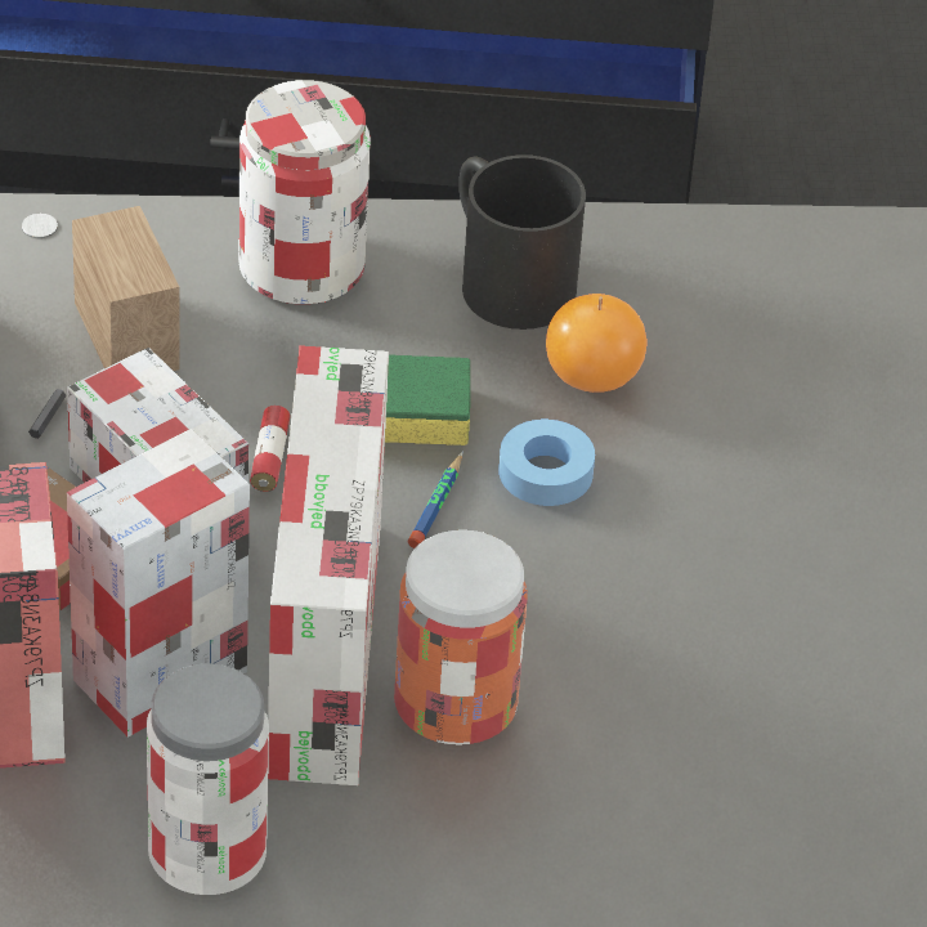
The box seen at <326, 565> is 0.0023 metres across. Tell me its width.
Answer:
That 0.0023 metres doesn't fit this picture. I'd estimate 0.06 metres.
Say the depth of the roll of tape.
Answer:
2.45 metres
